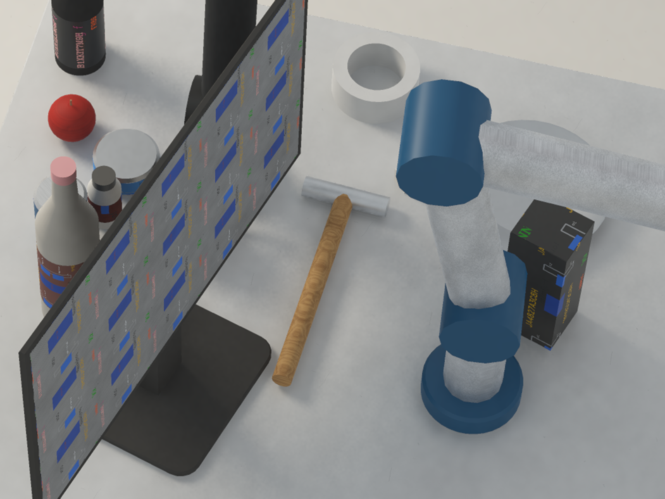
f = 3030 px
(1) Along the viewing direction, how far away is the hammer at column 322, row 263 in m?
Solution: 3.78 m
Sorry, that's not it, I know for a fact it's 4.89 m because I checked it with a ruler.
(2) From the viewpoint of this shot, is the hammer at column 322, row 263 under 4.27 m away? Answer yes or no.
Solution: No
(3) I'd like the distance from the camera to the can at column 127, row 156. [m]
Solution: 4.98 m
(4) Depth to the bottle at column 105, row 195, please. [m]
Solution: 4.88 m
